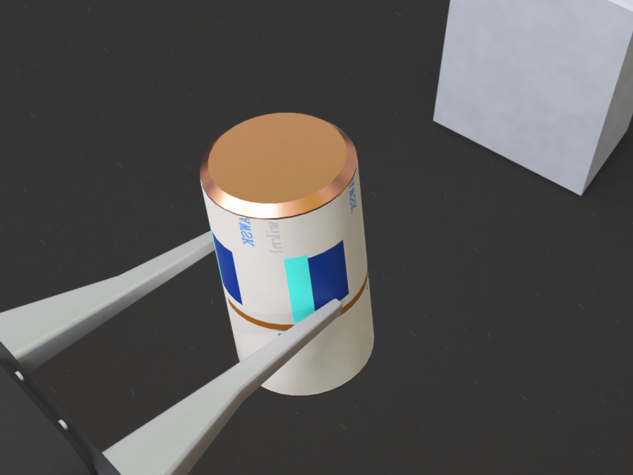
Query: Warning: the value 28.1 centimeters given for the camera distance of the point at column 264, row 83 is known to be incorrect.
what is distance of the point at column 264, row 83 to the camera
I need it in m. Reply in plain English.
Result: Somewhere near 1.777 metres.
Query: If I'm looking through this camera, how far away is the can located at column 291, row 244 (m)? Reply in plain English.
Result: Estimated at 0.493 metres.
